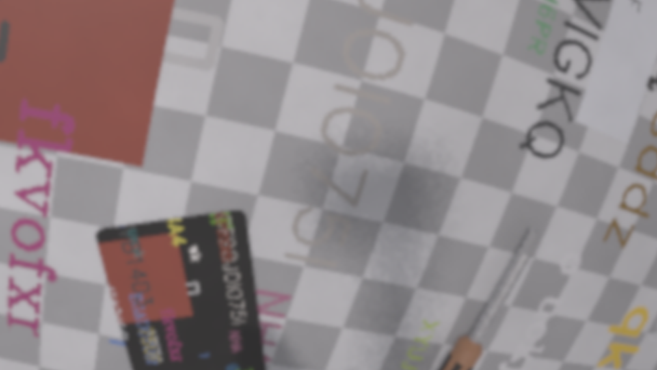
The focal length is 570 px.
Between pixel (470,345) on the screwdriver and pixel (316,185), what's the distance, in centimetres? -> 9.3 cm.
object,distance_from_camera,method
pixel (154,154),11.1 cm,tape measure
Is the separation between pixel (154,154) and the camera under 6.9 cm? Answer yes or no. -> No.
